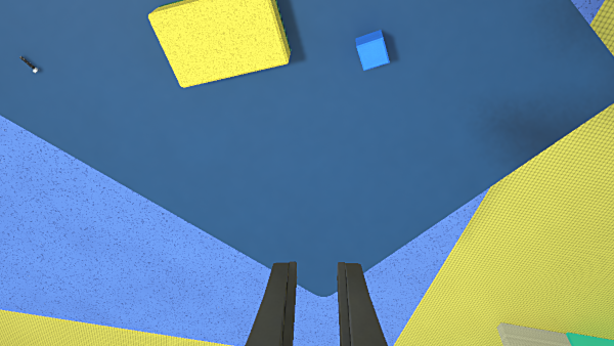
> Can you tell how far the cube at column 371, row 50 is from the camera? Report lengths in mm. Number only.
328
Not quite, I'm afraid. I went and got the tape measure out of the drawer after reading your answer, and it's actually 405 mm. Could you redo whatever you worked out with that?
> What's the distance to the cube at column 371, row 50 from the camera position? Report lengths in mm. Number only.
405
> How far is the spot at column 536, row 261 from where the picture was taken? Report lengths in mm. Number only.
1743
